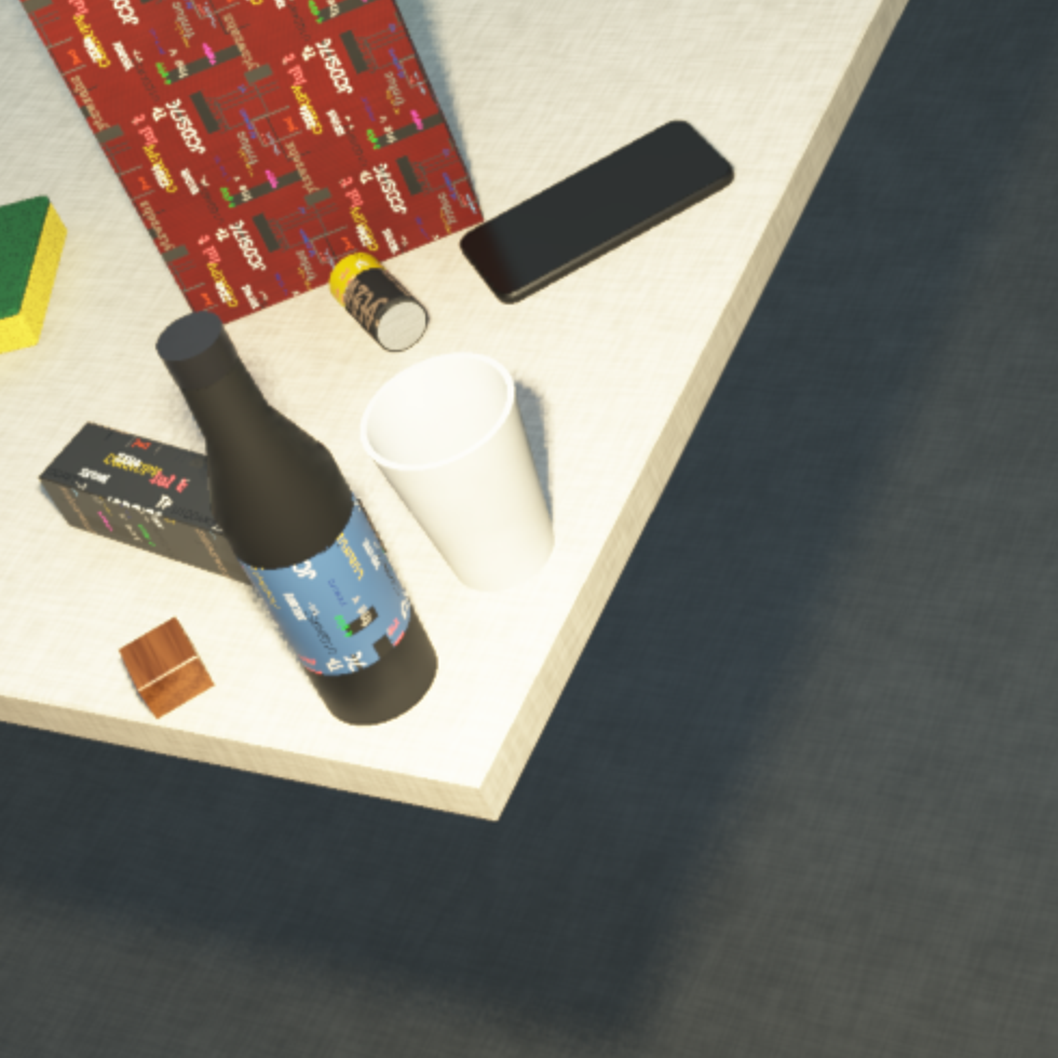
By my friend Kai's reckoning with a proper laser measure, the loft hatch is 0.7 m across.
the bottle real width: 0.057 m.
